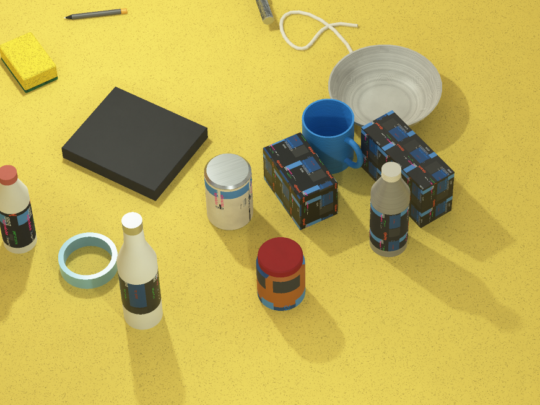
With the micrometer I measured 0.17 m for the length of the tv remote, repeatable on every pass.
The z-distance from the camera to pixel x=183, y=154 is 3.17 m.
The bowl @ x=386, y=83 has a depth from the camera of 3.29 m.
